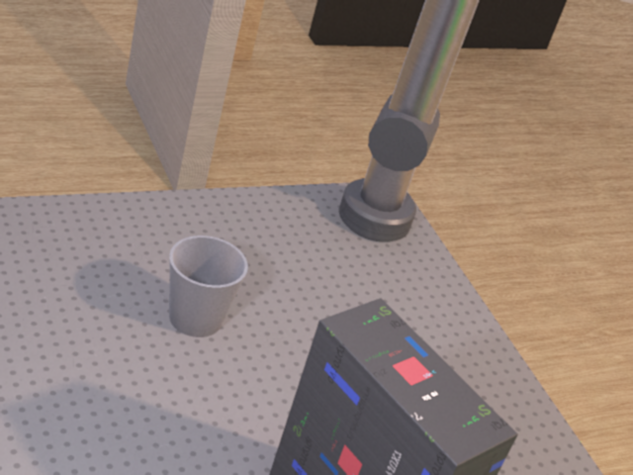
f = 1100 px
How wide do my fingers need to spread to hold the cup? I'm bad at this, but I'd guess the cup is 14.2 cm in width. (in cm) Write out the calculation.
Distance from the camera ~ 111.3 cm
Edges: (169, 286), (239, 286)
Apparent span = 239 - 169 = 70 px
Physical span = distance from the camera * apparent span / focal length = 111.3 * 70 / 1100 = 7.1 cm
